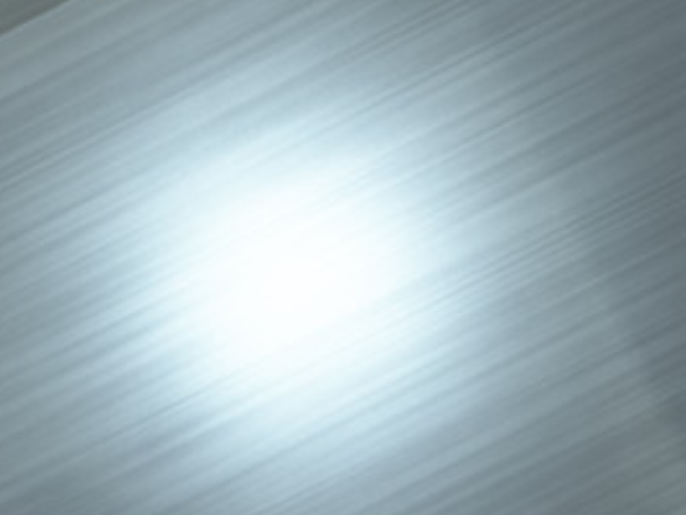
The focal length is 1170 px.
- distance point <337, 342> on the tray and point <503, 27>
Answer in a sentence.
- Measured point to point, point <337, 342> on the tray and point <503, 27> are 5.6 cm apart.
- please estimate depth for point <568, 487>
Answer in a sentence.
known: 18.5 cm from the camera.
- Point <568, 487> is at a depth of 18.5 cm.
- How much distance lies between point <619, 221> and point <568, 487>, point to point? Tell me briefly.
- Straight-line distance, point <619, 221> to point <568, 487>: 4.3 cm.
